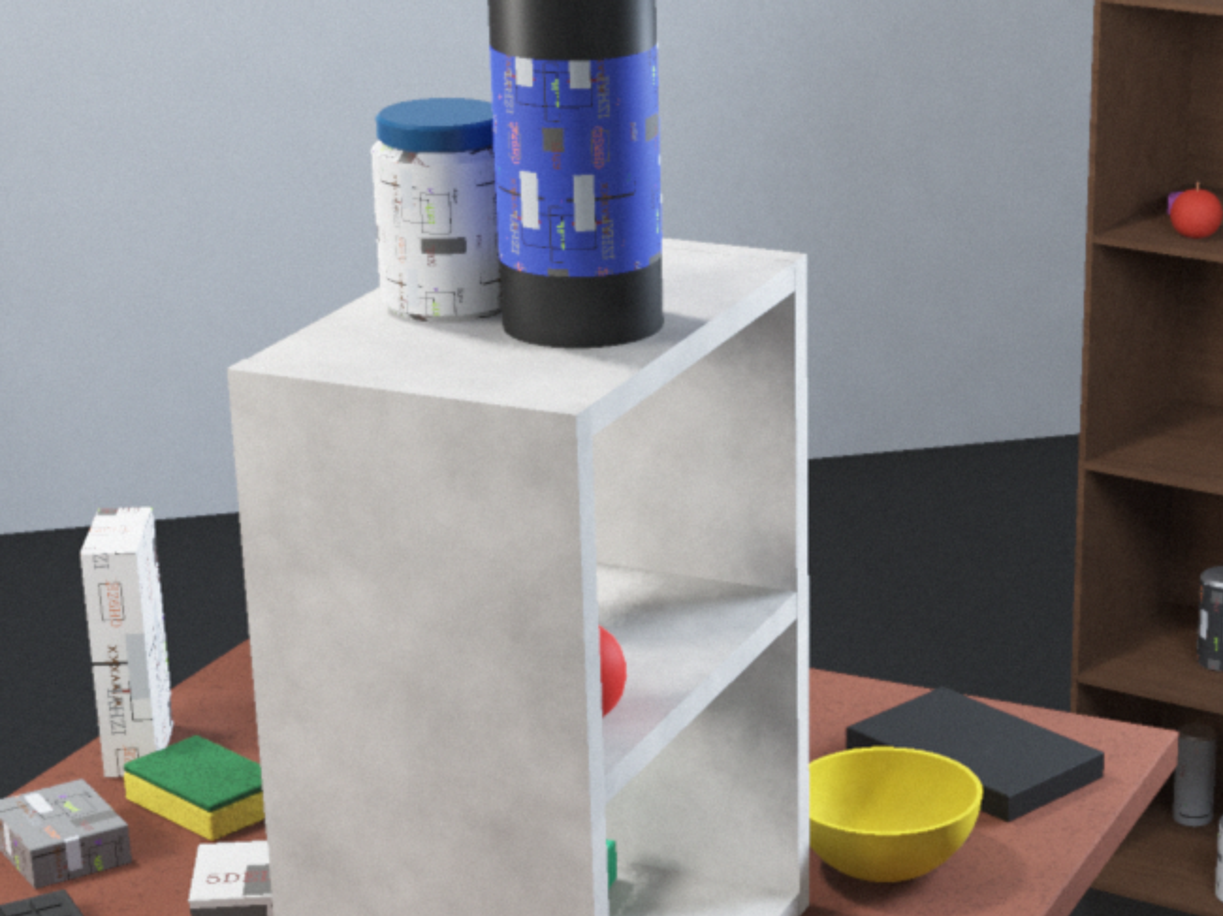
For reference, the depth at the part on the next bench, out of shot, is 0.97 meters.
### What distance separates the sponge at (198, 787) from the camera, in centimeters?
201 centimetres

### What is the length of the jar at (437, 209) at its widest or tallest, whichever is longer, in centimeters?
12 centimetres

